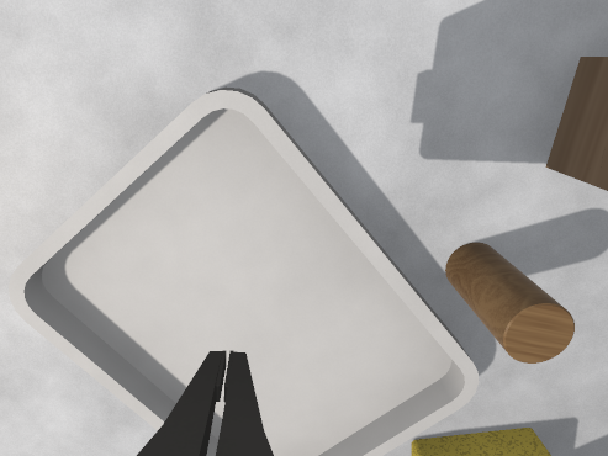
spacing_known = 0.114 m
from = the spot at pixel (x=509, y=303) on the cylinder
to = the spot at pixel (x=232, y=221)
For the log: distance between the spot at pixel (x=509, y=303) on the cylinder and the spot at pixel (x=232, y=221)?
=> 0.114 m
